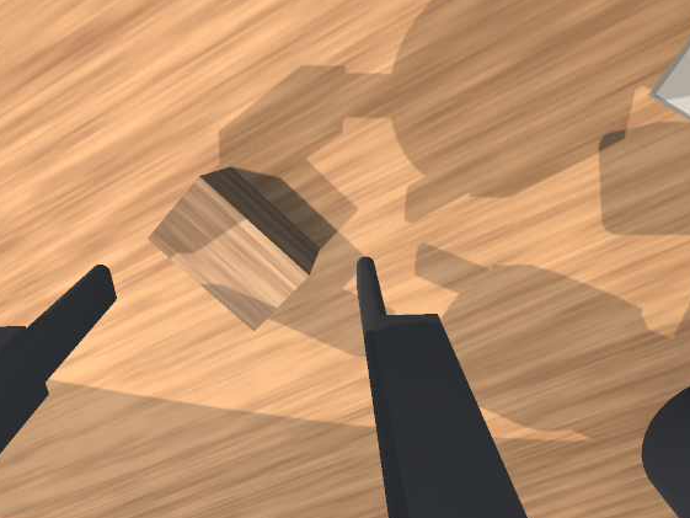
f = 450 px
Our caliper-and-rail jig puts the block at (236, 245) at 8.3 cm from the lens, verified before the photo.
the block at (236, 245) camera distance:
8.3 cm
